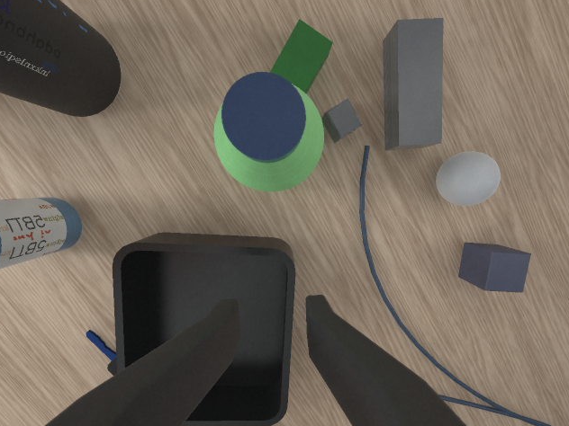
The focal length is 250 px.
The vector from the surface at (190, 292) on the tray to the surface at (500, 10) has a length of 34.8 cm.
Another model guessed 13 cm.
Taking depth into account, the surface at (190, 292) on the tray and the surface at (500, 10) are 34.8 cm apart.
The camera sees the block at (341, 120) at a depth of 18.9 cm.
